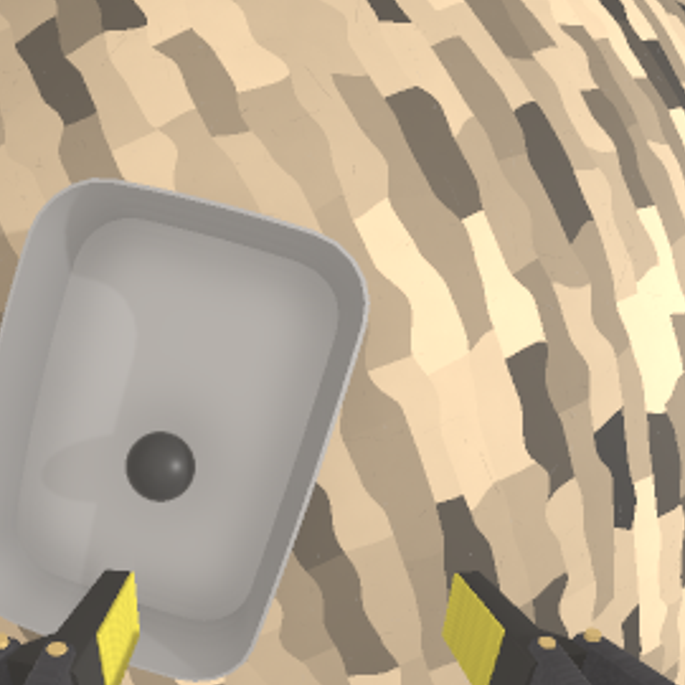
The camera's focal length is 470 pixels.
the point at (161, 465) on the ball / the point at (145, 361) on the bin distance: 73 mm
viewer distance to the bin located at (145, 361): 279 mm
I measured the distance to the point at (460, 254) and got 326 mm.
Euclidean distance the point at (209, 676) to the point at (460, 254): 317 mm
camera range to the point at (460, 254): 326 mm
